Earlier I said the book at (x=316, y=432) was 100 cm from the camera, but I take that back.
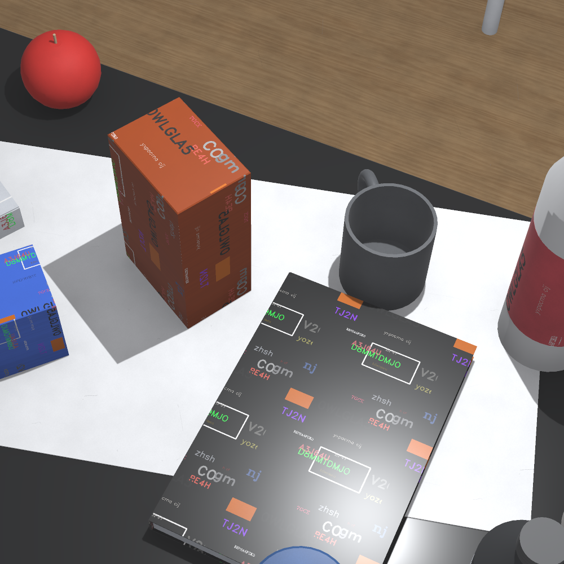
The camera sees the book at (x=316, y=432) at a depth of 88 cm.
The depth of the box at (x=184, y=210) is 82 cm.
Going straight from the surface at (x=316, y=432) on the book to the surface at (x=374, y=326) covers 11 cm.
